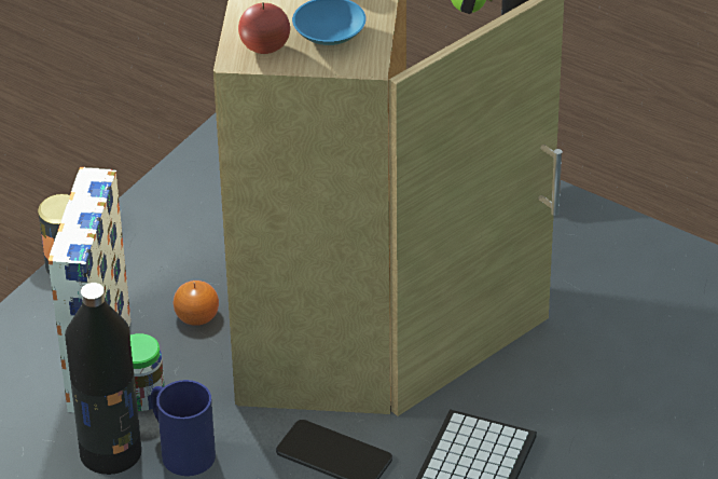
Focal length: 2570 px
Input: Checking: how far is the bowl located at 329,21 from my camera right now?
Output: 3.37 metres.
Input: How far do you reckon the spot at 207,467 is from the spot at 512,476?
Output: 0.43 metres.
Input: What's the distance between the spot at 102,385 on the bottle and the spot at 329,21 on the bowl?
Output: 0.59 metres.
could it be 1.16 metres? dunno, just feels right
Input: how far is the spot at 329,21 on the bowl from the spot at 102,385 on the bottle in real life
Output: 0.59 metres.
